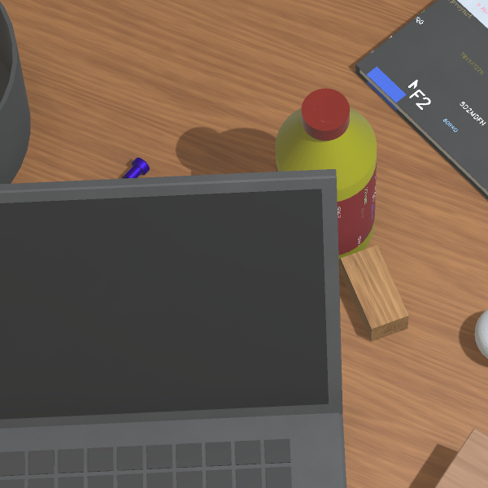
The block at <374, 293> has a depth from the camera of 1.53 m.
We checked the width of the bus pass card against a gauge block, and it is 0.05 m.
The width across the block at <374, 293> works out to 0.03 m.
